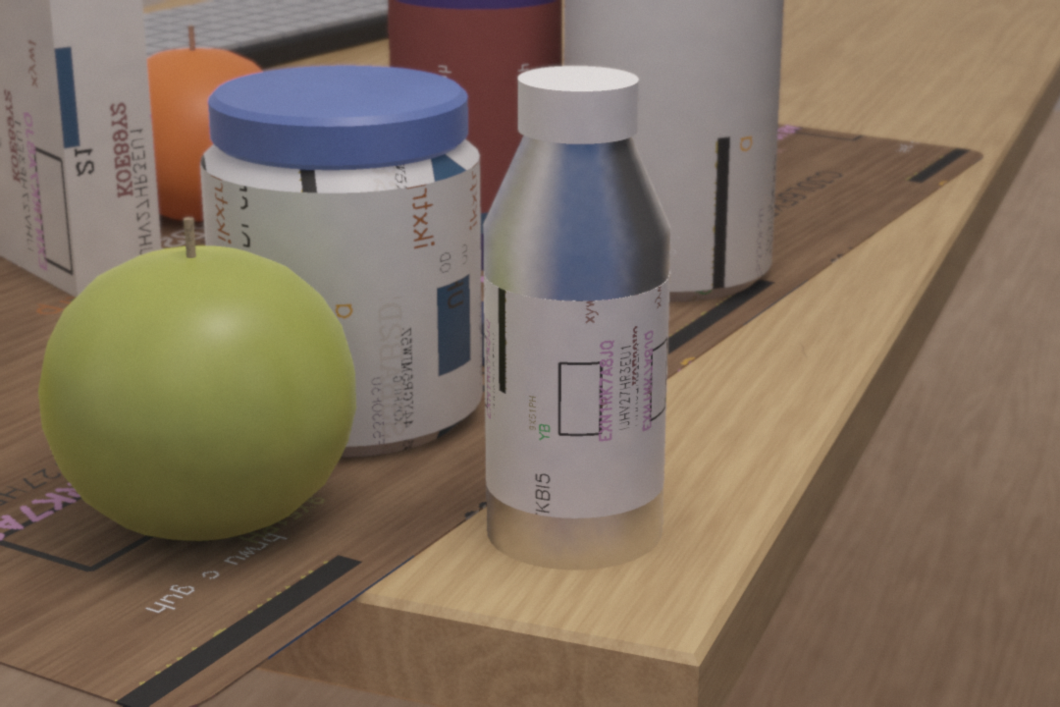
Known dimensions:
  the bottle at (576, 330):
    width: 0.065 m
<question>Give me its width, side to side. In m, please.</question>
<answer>0.065 m</answer>
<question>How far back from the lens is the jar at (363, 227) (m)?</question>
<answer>0.698 m</answer>
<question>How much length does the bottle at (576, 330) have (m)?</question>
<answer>0.18 m</answer>
